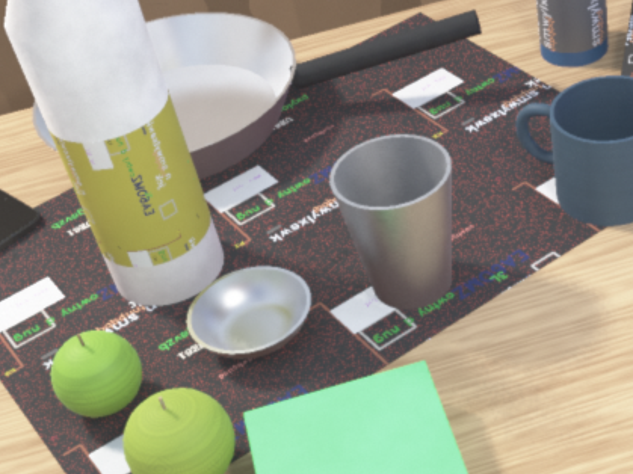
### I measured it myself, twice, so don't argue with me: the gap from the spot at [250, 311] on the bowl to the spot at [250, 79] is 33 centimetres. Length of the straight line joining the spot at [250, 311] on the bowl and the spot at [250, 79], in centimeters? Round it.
33 centimetres.

